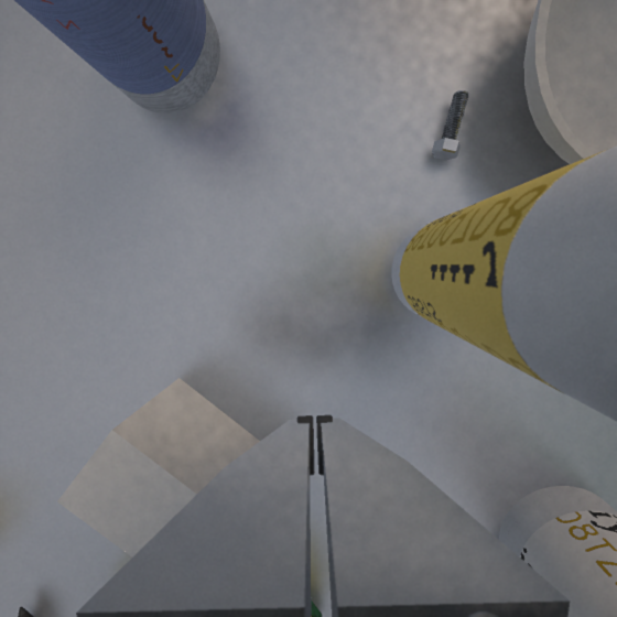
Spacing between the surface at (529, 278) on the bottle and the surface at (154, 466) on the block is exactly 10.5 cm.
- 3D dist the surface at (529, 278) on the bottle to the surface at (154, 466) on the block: 10.5 cm.
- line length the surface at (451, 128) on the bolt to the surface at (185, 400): 14.3 cm.
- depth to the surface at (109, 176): 11.9 cm.
